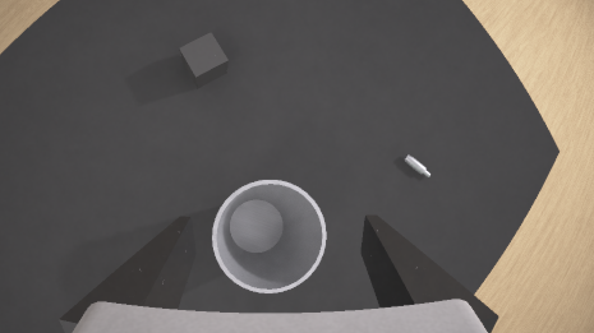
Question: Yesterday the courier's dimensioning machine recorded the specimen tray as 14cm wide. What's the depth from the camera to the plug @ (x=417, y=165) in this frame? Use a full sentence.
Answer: Along the camera's viewing axis, the plug @ (x=417, y=165) is 35.4cm out.

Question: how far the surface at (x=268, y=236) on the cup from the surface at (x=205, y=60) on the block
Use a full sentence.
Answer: A string stretched from the surface at (x=268, y=236) on the cup to the surface at (x=205, y=60) on the block would measure 17.6cm.

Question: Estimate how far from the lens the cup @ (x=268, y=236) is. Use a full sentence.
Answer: The scene depth at the cup @ (x=268, y=236) is 31.6cm.

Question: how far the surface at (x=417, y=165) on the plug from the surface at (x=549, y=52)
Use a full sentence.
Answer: Between the surface at (x=417, y=165) on the plug and the surface at (x=549, y=52), the distance is 178.6cm.

